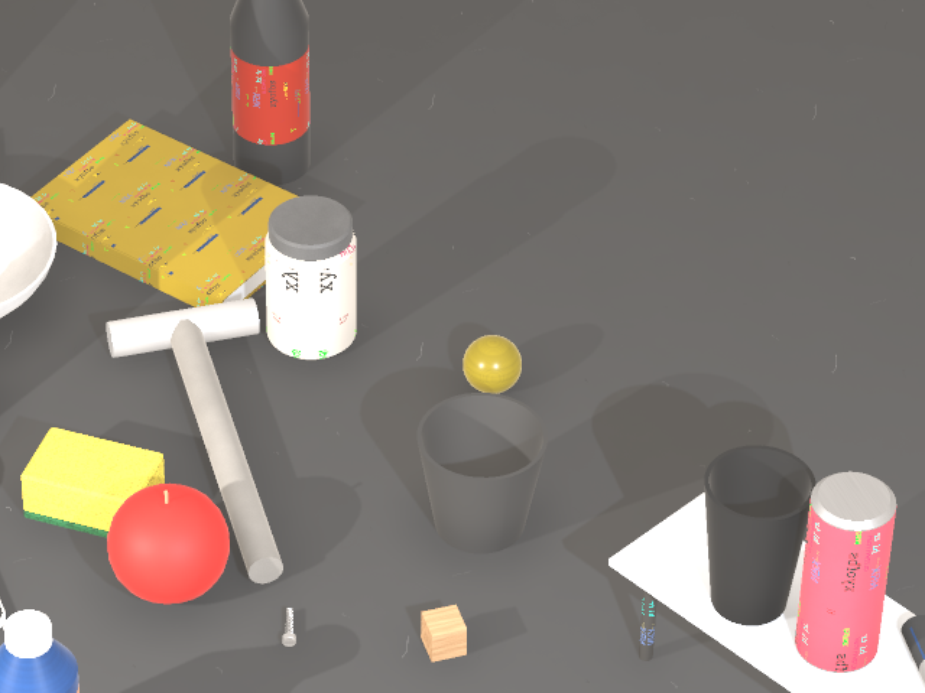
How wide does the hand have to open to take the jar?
approximately 0.06 m
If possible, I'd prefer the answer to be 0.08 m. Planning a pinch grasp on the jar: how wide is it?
approximately 0.06 m
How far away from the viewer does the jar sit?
approximately 2.68 m
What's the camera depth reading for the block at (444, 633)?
approximately 2.49 m
